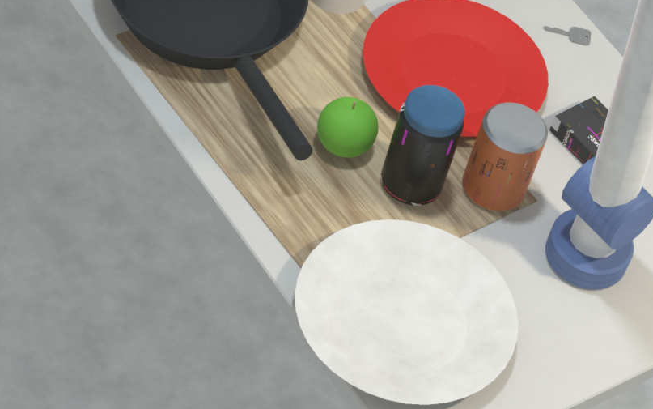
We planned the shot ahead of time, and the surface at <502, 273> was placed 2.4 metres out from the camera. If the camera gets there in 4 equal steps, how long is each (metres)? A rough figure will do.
0.6 metres
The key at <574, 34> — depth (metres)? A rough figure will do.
2.7 metres
